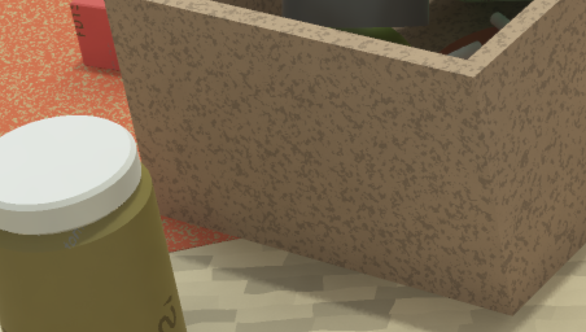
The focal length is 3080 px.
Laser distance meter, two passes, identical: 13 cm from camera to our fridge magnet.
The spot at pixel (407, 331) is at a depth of 131 cm.
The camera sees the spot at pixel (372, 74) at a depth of 128 cm.
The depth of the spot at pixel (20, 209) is 124 cm.
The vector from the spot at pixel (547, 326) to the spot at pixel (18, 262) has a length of 23 cm.
